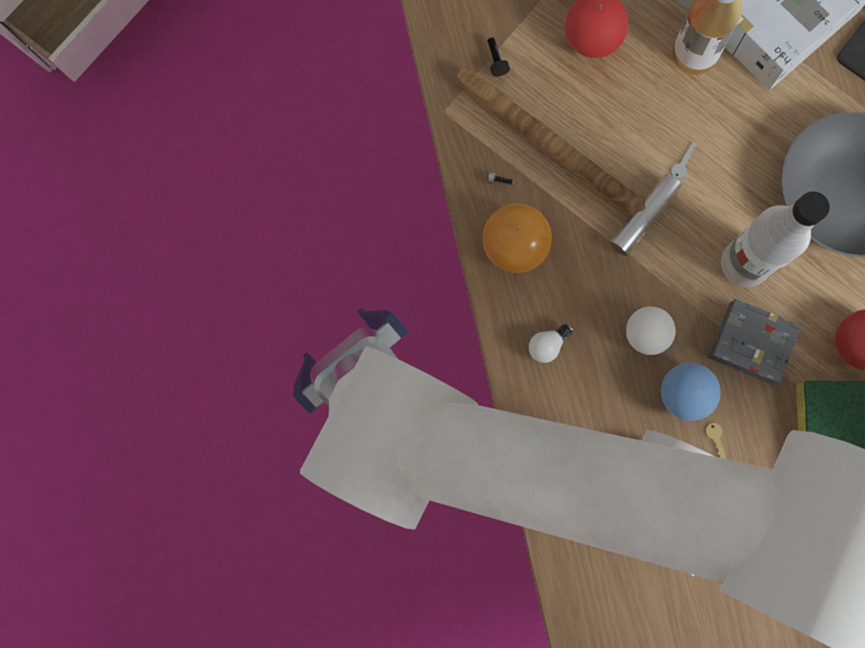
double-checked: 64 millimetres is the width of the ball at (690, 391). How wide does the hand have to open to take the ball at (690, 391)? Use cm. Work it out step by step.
Physical span ≈ 6.4 cm, as given
Answer: 6.4 cm
